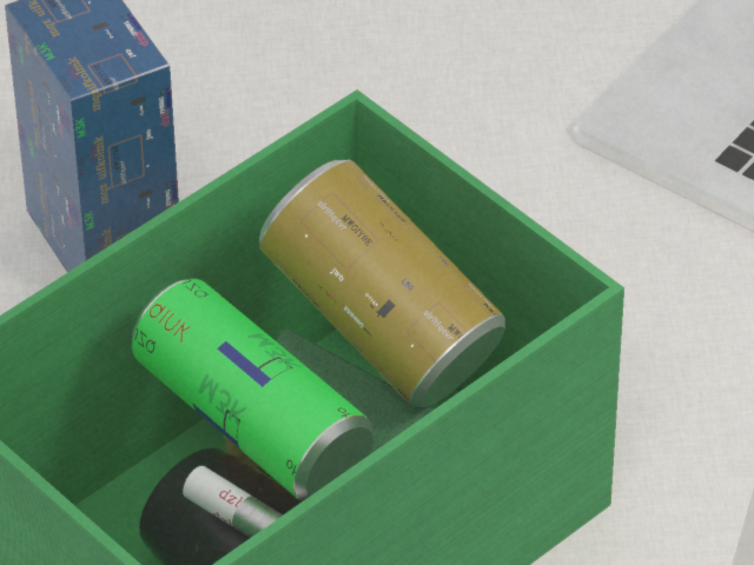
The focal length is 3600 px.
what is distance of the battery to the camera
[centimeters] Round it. about 180 cm
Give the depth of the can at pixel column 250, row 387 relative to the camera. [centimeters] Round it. about 180 cm
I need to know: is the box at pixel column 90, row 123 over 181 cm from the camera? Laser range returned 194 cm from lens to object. yes
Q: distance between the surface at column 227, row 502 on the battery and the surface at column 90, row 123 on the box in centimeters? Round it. about 26 cm
